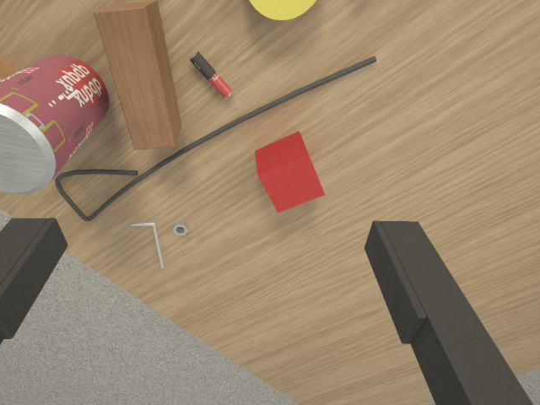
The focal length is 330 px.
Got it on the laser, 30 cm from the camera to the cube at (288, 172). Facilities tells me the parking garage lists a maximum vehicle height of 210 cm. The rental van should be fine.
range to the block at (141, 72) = 23.6 cm
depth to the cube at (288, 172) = 30 cm
